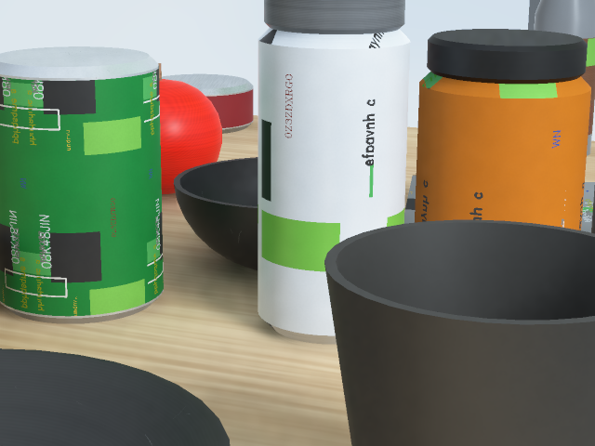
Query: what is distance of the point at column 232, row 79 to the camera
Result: 962 millimeters.
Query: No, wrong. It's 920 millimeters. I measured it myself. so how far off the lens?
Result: 920 millimeters.
